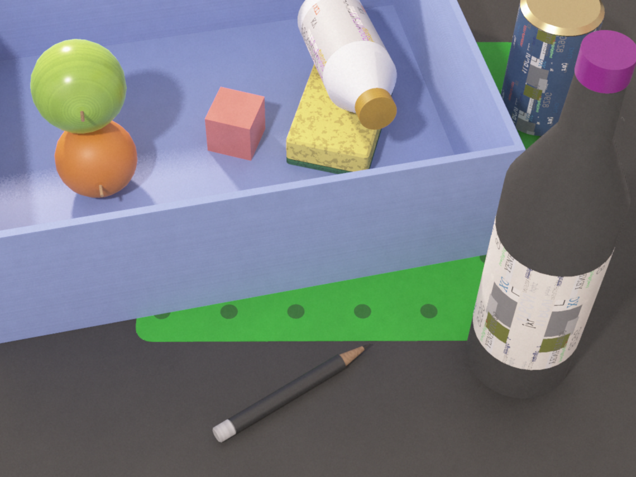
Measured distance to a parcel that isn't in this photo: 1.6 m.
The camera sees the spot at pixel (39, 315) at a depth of 0.803 m.
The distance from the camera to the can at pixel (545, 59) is 0.879 m.
